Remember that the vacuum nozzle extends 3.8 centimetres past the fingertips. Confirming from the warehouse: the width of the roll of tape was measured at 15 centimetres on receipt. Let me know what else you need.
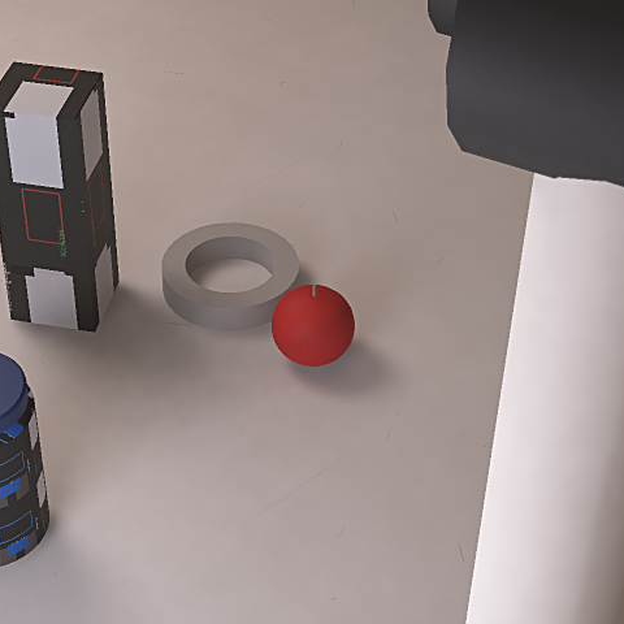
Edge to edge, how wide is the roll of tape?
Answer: 15 centimetres.
